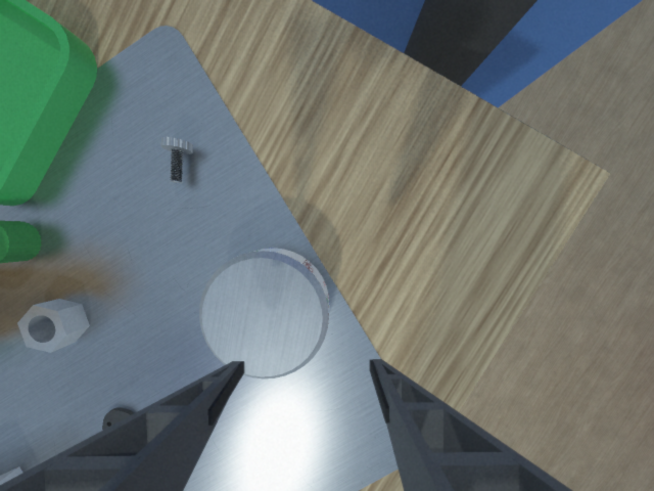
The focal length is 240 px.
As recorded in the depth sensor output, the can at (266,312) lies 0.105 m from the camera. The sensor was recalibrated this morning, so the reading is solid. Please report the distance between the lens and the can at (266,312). 0.105 m
